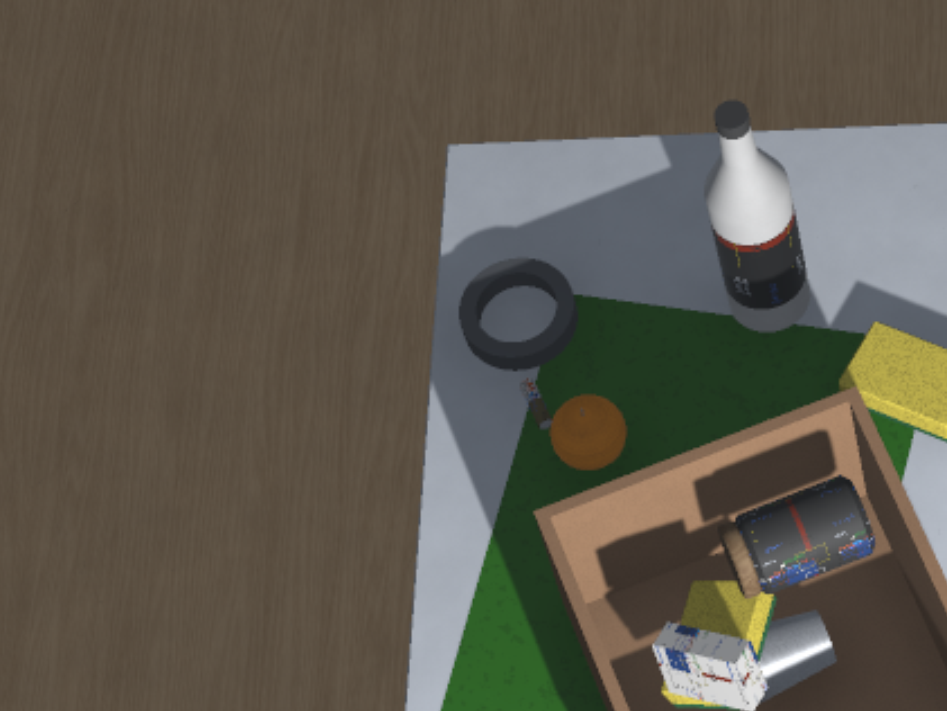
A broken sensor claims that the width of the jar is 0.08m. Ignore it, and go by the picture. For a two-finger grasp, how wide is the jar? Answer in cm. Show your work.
Distance ≈ 371.7 cm
Endpoints: (781, 497), (812, 577)
Size in the image = √((812 - 781)² + (577 - 497)²) = 86 px
Focal length ≈ 4360 px
True size = distance × size in the image / focal length = 371.7 × 86 / 4360 = 7.3 cm
